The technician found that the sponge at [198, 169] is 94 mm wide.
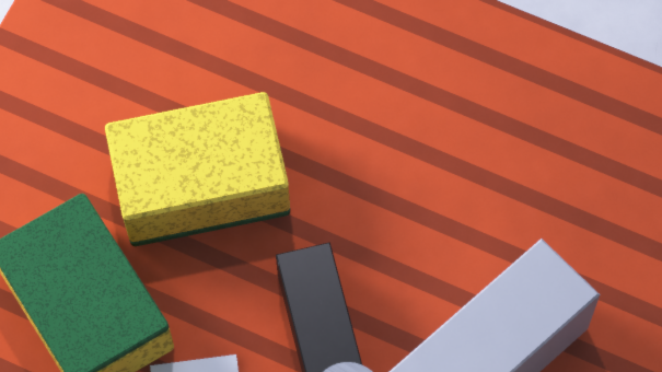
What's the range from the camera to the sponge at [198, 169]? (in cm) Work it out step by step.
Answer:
Real span ≈ 9.4 cm (your figure)
Edge pixels: (116, 186), (280, 153)
Span in pixels = √((280 - 116)² + (186 - 153)²) = 167 px
Focal length ≈ 1790 px
Distance from the camera = focal length · real span / span in pixels = 1790 · 9.4 / 167 = 100.8 cm
